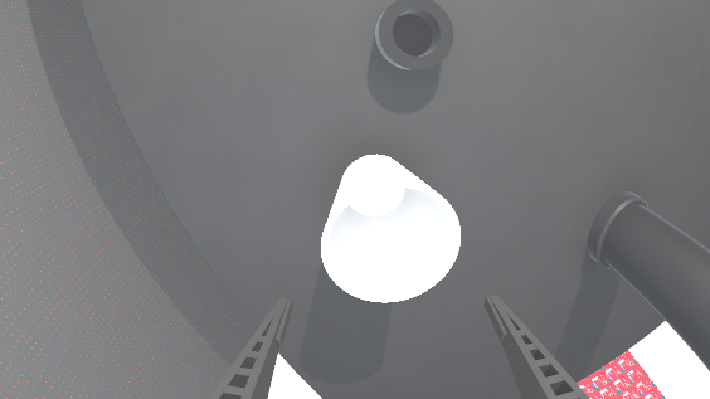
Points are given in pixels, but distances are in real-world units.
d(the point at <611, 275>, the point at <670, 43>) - 29 cm.
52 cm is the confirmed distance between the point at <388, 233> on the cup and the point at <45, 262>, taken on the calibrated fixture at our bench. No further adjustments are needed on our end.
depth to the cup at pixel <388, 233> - 23 cm.
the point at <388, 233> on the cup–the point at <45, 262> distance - 52 cm.
